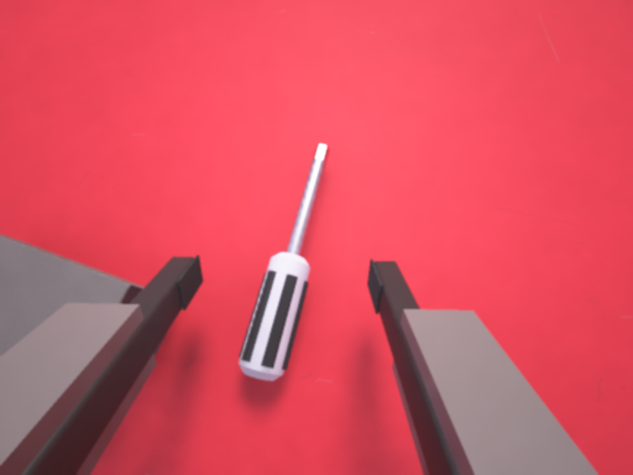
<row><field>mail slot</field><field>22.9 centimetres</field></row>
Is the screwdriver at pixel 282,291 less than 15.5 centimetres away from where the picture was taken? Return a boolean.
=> true
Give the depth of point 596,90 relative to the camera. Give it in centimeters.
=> 18.5
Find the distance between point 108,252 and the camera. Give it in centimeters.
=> 14.9
